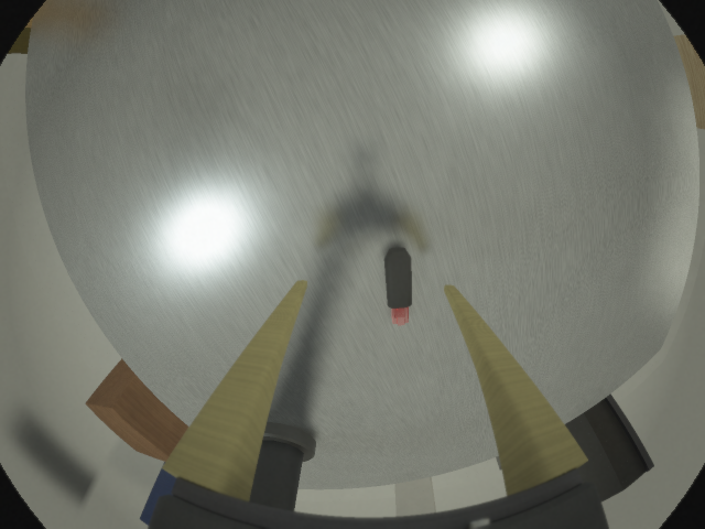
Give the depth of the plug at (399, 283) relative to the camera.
159 mm

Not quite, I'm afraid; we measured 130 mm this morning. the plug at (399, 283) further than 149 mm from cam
no

